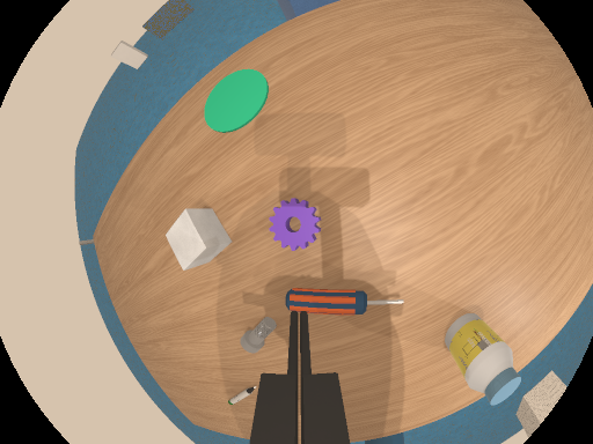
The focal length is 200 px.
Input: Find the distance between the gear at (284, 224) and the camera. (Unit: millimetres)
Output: 171
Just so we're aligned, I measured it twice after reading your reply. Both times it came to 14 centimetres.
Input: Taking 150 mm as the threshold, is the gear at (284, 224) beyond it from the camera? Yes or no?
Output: No.
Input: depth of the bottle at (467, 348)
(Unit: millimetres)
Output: 81
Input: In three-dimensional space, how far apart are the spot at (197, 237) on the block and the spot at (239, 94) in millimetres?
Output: 135
